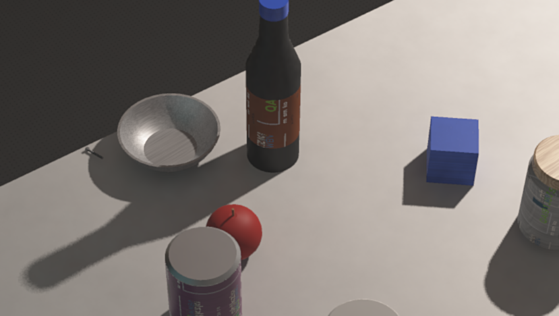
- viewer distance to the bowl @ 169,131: 1.6 m.
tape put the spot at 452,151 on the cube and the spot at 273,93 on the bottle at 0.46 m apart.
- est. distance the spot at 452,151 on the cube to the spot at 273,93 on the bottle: 0.46 m.
